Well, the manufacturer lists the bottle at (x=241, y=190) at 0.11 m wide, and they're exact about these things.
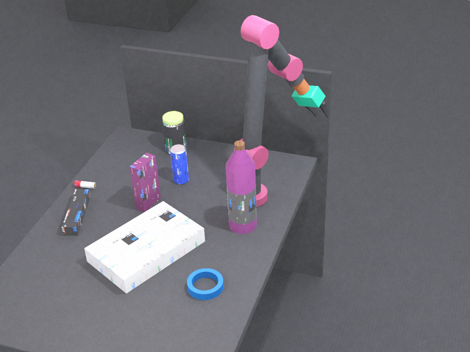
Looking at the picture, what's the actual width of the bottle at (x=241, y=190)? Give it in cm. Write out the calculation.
Physical size = 11.0 cm, as given
There's nothing to calculate: the width is 11.0 cm.
